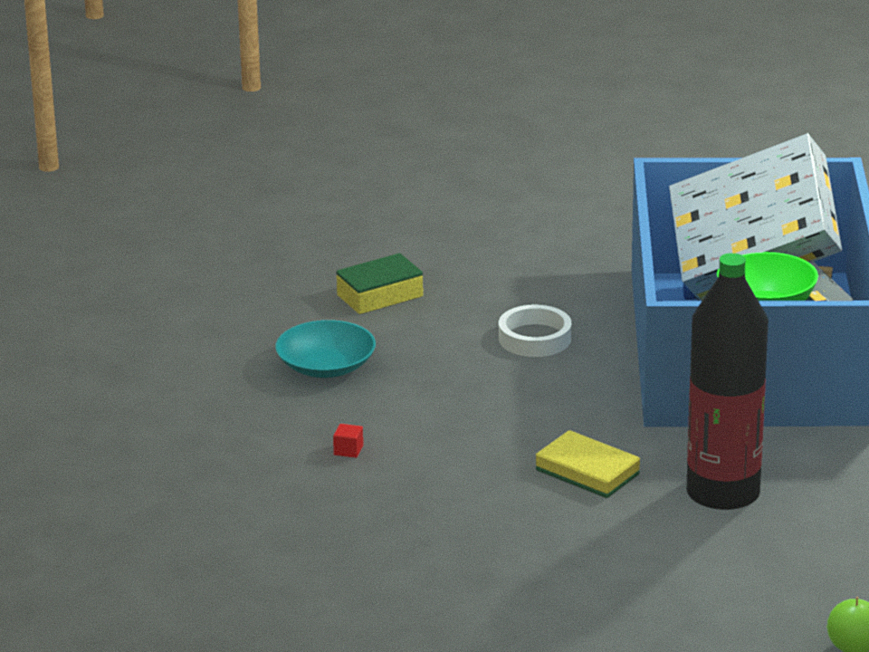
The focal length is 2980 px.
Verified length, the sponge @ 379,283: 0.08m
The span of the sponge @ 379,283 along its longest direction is 0.08m.
